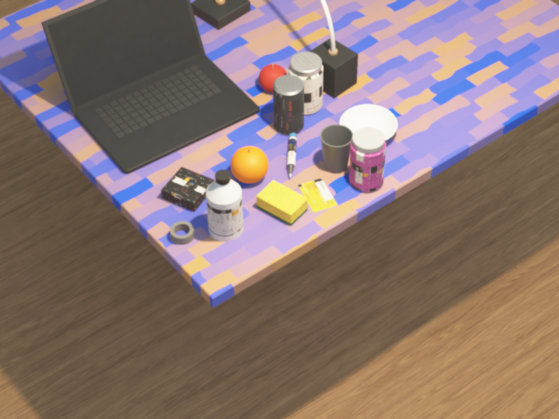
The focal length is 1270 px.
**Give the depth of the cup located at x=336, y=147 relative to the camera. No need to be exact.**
2.6 metres

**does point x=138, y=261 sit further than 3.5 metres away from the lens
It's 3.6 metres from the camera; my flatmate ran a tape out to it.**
yes

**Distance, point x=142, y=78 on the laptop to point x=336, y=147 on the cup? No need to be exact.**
0.6 metres

